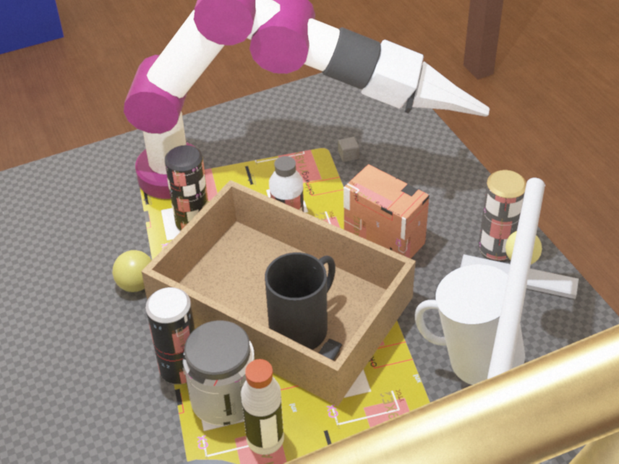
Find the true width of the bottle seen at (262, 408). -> ~1.7 in
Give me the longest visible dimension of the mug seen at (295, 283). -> ~4.3 in
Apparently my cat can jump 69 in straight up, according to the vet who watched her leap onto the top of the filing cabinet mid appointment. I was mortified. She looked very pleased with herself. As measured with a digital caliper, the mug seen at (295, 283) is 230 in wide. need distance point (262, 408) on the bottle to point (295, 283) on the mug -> ~8.8 in
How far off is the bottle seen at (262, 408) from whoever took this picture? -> ~42.4 in
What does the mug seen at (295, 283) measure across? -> About 3.1 in, going by the photo. Is 230 in a typo?
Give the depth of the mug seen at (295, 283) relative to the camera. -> ~49.9 in
